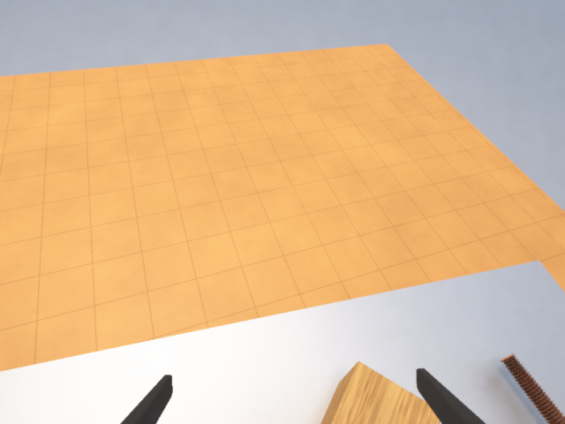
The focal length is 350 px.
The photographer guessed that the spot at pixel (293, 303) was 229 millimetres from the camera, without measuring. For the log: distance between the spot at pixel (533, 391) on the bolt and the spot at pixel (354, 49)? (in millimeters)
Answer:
About 500 millimetres.
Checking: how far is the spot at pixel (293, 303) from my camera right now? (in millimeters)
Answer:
About 278 millimetres.
